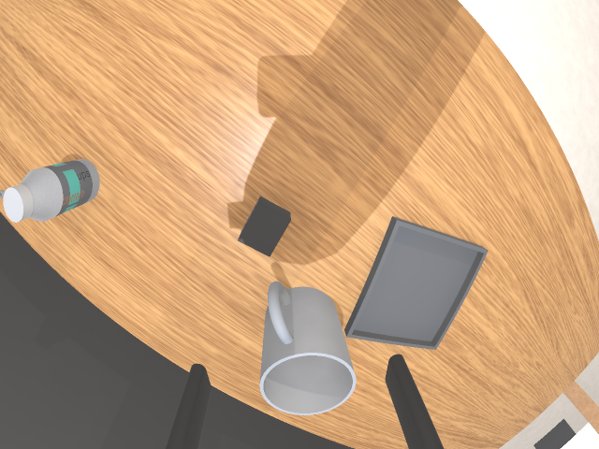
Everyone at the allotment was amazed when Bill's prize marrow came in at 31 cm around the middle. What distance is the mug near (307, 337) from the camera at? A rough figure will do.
24 cm.
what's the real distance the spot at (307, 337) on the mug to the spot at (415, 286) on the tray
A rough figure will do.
They're about 16 cm apart.
